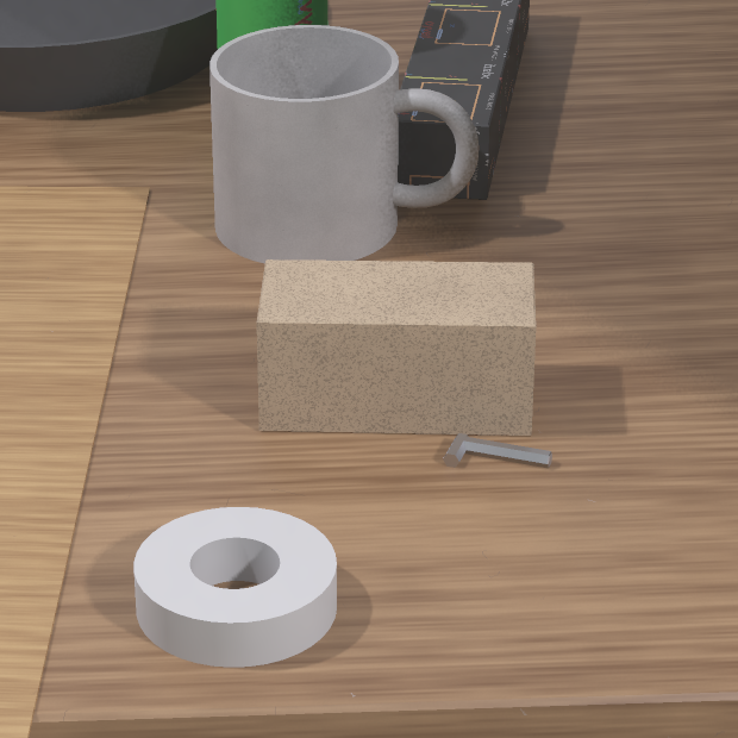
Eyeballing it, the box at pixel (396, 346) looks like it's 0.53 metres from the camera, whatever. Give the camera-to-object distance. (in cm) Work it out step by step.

Real size: about 6.9 cm
Edges: (395, 432), (397, 261)
Size in the image = sqrt((397 - 395)^2 + (432 - 261)^2) = 171 px
Focal length: about 2570 px
Distance from the camera = focal length * real size / size in the image = 2570 * 6.9 / 171 = 103.7 cm
